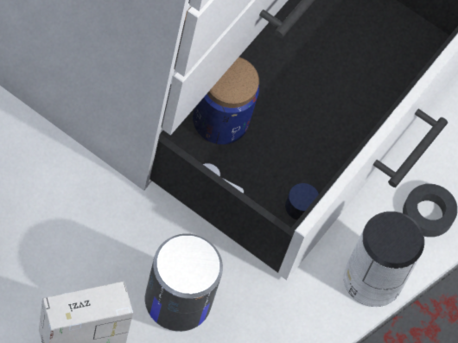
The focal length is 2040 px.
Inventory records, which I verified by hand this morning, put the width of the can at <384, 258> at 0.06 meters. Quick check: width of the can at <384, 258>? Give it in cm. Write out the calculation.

True size = 6.0 cm (your figure)
Answer: 6.0 cm
